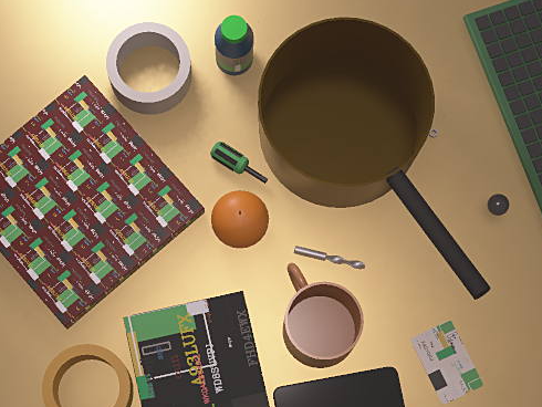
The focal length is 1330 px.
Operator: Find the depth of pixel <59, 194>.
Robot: 1.57 metres, roughly.
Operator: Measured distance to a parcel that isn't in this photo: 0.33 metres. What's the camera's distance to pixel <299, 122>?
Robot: It's roughly 1.62 metres from the lens.
